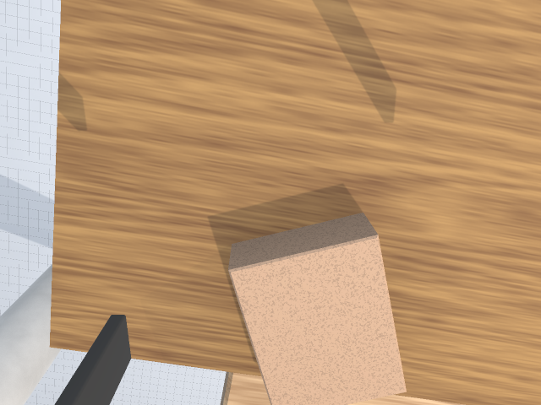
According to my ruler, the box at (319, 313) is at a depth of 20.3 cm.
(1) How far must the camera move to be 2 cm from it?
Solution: That would be 18.3 cm.
